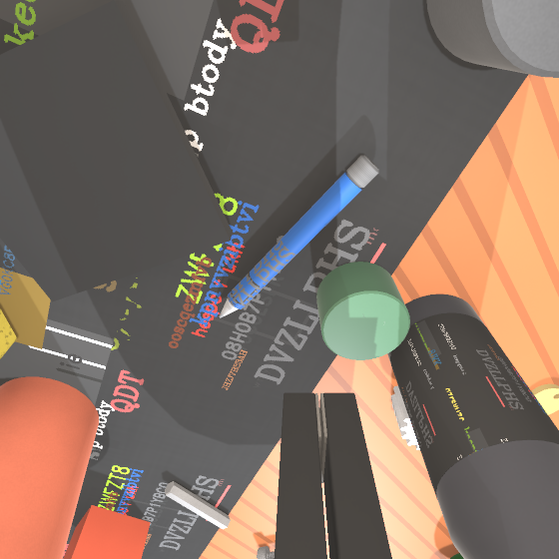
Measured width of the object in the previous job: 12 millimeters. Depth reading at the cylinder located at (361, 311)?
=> roughly 164 millimeters
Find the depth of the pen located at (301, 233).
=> roughly 163 millimeters
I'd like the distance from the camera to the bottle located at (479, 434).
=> roughly 130 millimeters
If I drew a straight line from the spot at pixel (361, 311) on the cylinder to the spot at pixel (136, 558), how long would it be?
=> roughly 239 millimeters
